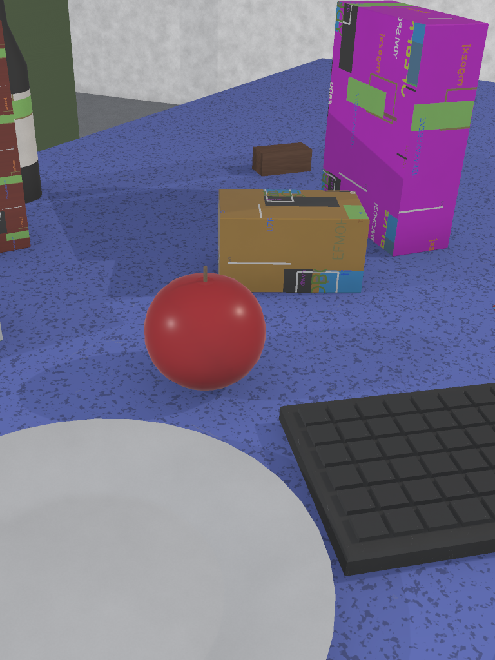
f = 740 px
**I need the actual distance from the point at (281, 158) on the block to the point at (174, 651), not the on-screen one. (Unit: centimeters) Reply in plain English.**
From the point at (281, 158) on the block to the point at (174, 651) it is 67.2 centimeters.

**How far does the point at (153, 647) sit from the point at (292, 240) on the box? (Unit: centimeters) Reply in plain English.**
The vector from the point at (292, 240) on the box to the point at (153, 647) has a length of 36.3 centimeters.

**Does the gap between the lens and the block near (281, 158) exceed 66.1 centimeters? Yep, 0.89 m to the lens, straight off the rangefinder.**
Yep.

